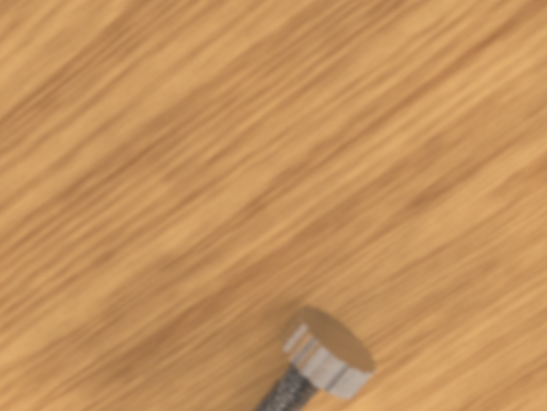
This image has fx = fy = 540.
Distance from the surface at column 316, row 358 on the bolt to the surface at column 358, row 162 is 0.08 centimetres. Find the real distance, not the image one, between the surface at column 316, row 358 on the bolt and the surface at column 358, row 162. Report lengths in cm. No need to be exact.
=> About 5 centimetres, going by the photo. Is 0.08 centimetres a typo?
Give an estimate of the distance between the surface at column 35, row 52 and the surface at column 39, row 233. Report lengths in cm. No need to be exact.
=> 4 centimetres
